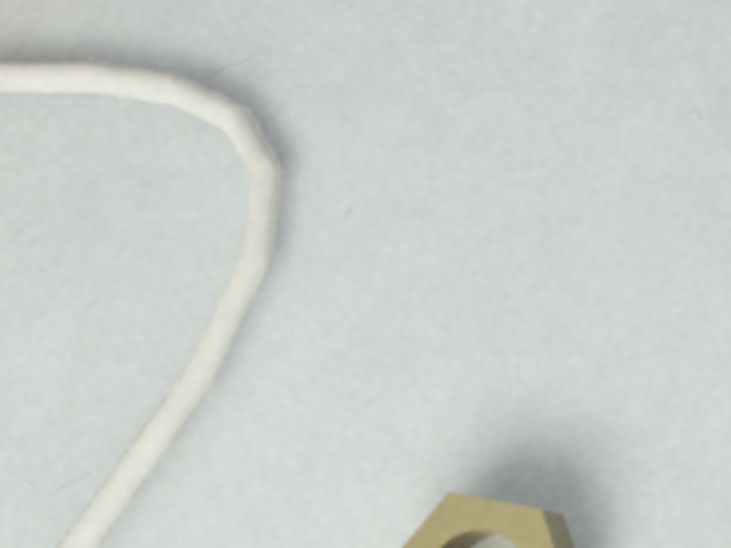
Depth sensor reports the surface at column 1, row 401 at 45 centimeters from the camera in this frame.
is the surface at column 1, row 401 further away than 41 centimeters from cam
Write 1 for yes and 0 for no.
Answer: 1
